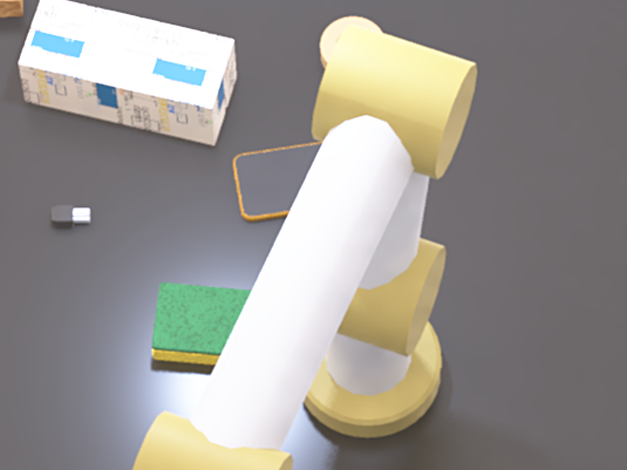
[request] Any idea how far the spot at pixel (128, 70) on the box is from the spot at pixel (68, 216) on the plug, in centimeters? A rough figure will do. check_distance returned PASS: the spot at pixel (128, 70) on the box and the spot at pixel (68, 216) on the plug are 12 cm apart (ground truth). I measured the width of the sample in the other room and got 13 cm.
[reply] 12
